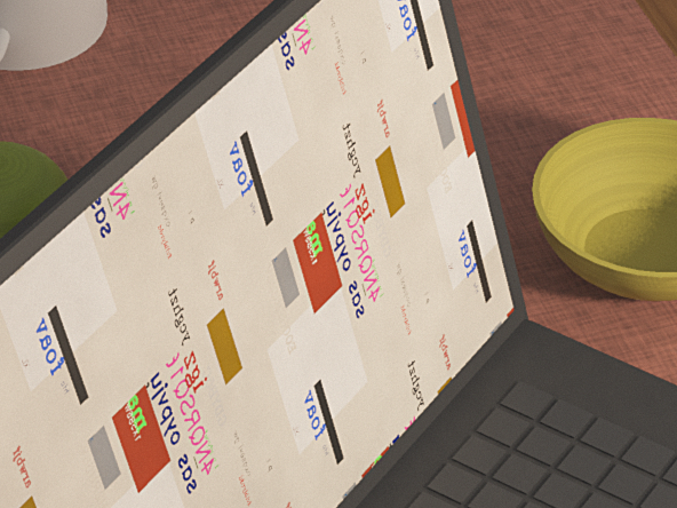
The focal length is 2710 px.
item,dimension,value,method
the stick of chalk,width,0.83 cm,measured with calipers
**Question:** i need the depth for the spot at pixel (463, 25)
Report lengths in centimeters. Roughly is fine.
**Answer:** 133

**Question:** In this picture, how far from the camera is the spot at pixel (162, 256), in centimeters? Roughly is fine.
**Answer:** 96

